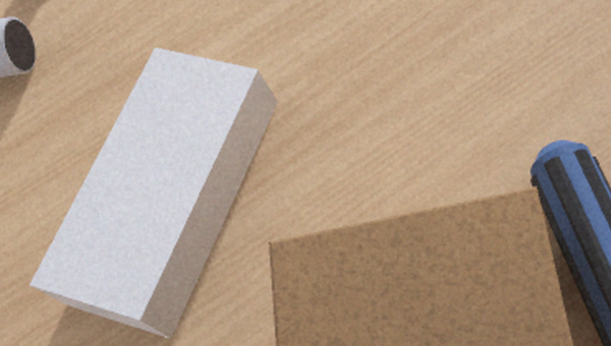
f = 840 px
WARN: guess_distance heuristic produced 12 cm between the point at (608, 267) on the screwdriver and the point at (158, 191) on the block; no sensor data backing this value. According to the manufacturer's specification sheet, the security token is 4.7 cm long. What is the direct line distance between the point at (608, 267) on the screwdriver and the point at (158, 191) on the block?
9.6 cm
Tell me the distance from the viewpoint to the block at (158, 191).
18.8 cm
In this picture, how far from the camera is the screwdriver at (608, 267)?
15.2 cm
